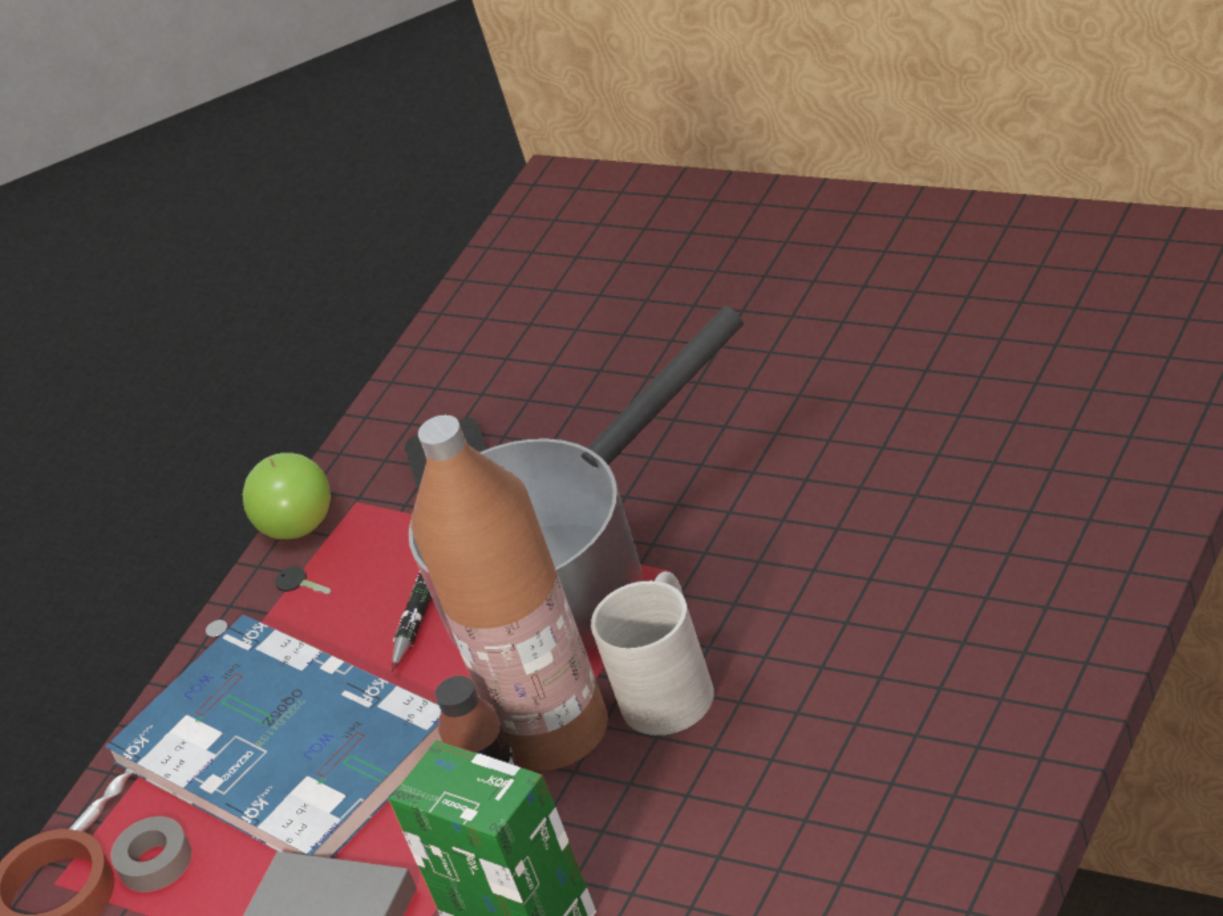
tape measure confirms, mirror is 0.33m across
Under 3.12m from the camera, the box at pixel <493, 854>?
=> yes
